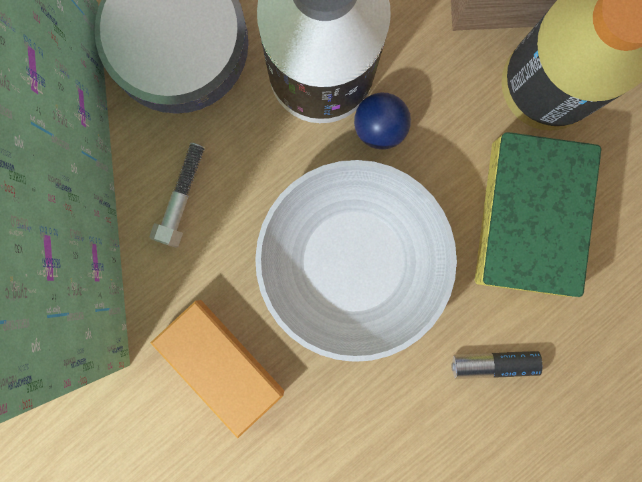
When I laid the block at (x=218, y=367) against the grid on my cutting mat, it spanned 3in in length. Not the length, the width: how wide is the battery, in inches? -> 0.6in
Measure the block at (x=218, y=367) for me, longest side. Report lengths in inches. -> 3in
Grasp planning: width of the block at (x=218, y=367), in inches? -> 1.5in
